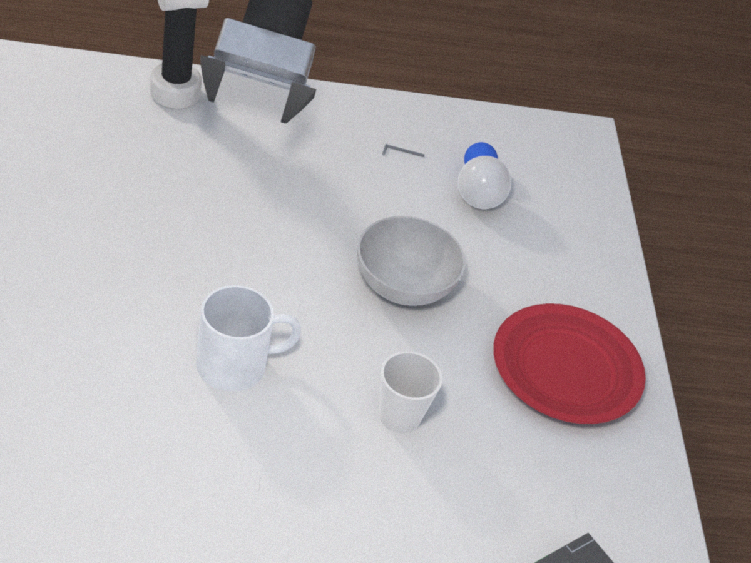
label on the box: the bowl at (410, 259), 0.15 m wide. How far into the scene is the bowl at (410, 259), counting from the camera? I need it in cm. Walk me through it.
Actual span: about 15.0 cm (as stated)
Endpoints: (358, 244), (461, 278)
Apparent span = sqrt((461 - 358)^2 + (278 - 244)^2) = 108 px
Focal length: about 1280 px
Distance = focal length * actual span / apparent span = 1280 * 15.0 / 108 = 177.8 cm
